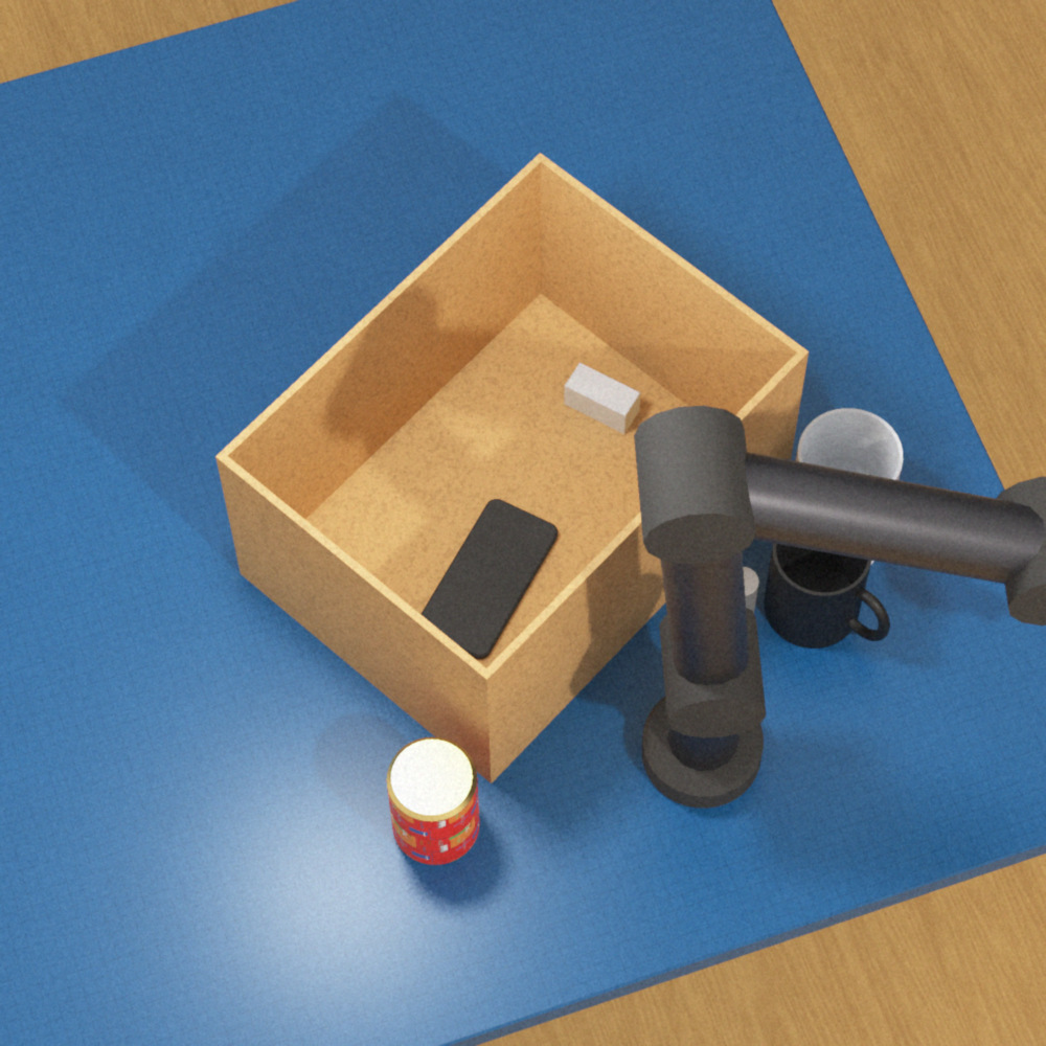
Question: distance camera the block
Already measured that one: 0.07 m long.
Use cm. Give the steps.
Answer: Real span ≈ 7.0 cm (your figure)
Endpoints: (568, 381), (635, 415)
Span in pixels = √((635 − 568)² + (415 − 381)²) = 75 px
Focal length ≈ 2870 px
Depth = focal length × real span ÷ span in pixels = 2870 × 7.0 ÷ 75 = 267.9 cm
